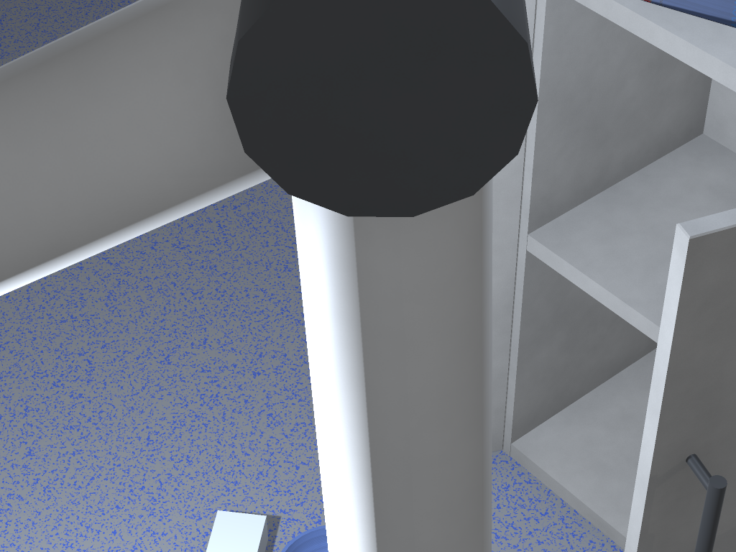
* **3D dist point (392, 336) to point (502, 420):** 73.8 centimeters
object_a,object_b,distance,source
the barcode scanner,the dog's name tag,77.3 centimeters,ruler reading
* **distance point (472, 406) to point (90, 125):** 22.3 centimeters
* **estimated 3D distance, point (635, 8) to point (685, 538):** 35 centimeters
